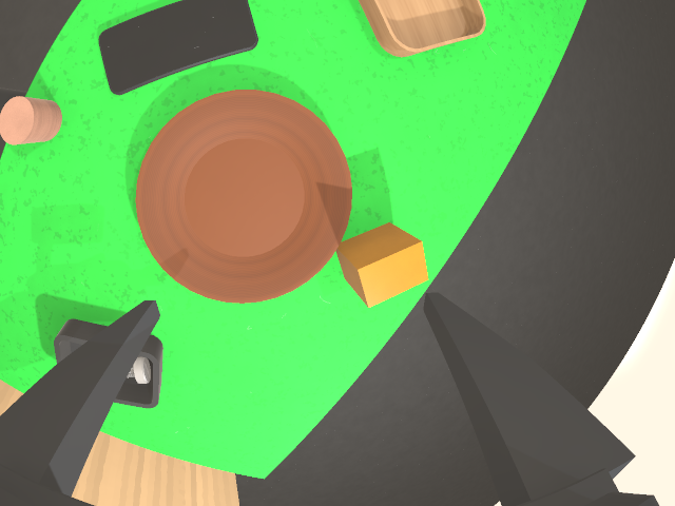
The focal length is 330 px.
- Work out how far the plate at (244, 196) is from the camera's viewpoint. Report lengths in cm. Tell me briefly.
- Approximately 29 cm.
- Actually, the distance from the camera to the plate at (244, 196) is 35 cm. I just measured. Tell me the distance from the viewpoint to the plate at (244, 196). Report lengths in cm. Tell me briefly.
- From what you told me, 35 cm.
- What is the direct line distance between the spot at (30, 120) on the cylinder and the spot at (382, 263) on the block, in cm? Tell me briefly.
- I get 39 cm.
